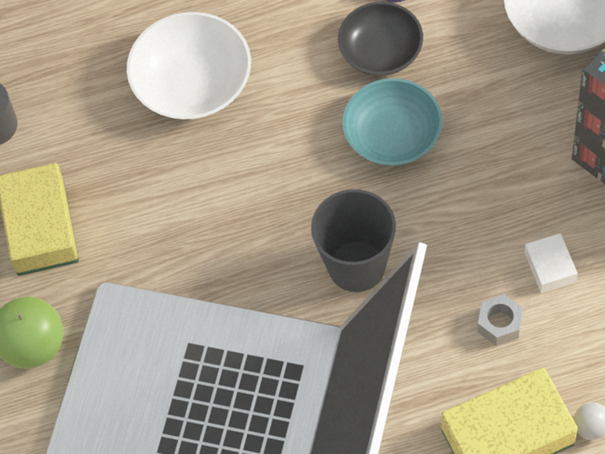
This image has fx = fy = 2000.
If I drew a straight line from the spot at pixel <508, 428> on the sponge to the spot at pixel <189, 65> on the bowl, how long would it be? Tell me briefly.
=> Straight line: 0.51 metres.
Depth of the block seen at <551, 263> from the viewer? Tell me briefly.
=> 1.87 metres or so.
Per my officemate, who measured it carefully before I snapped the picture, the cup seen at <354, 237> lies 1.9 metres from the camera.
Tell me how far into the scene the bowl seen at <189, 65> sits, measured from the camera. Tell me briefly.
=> Depth: 2.01 metres.
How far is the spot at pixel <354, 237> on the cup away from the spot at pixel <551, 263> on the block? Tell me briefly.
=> Straight line: 0.19 metres.
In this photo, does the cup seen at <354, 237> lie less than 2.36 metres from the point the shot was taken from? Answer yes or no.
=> Yes
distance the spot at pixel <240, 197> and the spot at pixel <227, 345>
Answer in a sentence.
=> I get 0.16 metres.
